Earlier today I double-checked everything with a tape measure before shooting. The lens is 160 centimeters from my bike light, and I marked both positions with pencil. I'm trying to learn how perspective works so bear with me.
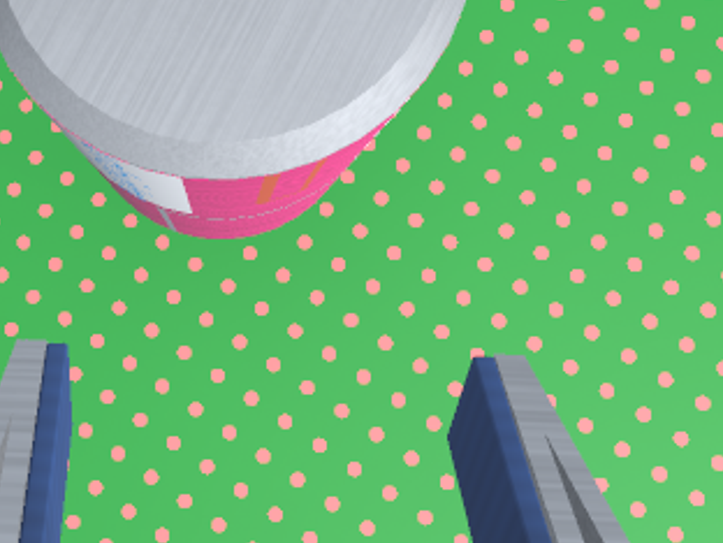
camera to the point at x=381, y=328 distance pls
~25 centimeters.
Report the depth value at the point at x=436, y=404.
~25 centimeters.
